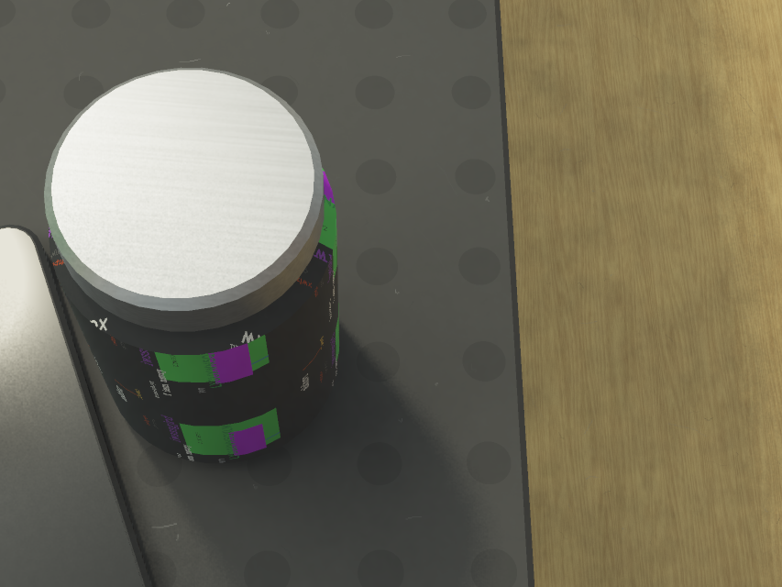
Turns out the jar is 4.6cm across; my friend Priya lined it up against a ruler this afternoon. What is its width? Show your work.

Real span ≈ 4.6 cm (from the question)
Answer: 4.6 cm
